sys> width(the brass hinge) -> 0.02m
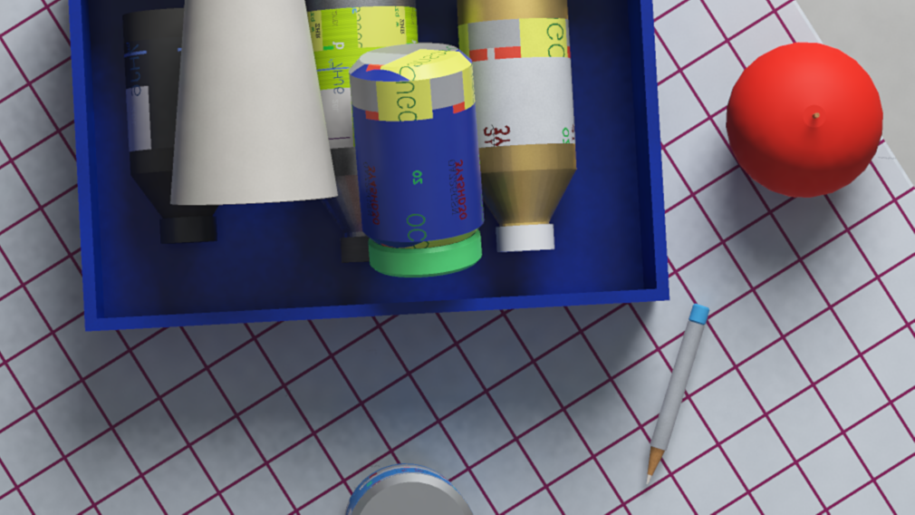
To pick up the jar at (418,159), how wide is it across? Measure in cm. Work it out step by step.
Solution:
Distance from the camera ≈ 182.4 cm
Edge pixels: (357, 165), (478, 155)
Size in pixels = √((478 − 357)² + (165 − 155)²) = 121 px
Focal length ≈ 3620 px
Real size = distance from the camera × size in pixels / focal length = 182.4 × 121 / 3620 = 6.1 cm
